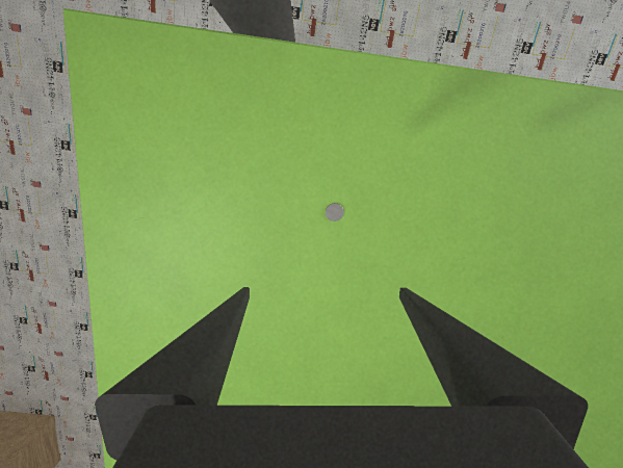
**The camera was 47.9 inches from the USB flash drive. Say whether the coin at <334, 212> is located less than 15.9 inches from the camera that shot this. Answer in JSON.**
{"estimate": true}

